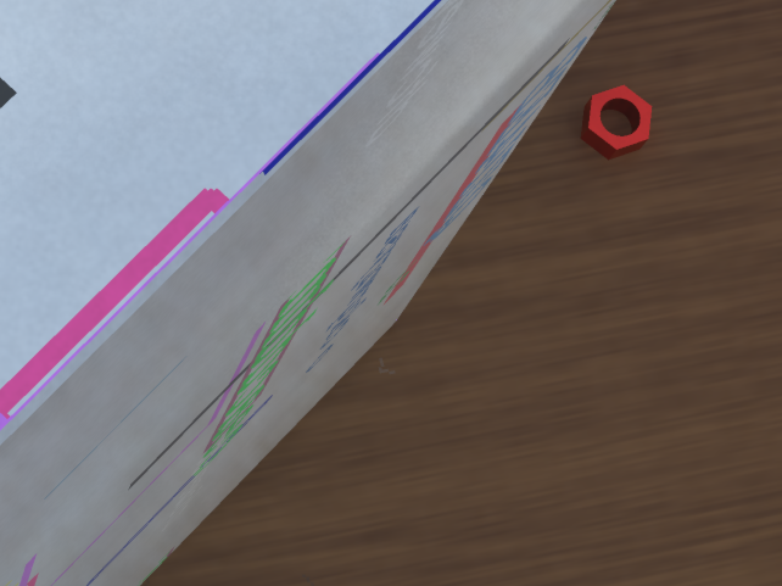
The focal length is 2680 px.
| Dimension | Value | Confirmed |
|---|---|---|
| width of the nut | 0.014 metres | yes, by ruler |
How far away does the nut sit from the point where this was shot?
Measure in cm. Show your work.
Real span = 1.4 cm (as stated)
Endpoints: (589, 101), (644, 144)
Apparent span = √((644 - 589)² + (144 - 101)²) = 70 px
Depth = focal length × real span / apparent span = 2680 × 1.4 / 70 = 53.6 cm
